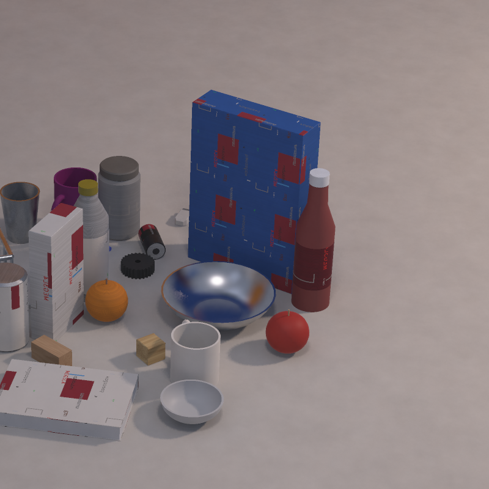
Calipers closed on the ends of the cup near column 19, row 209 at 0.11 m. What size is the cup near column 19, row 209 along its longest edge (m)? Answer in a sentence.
It's 0.11 m long.
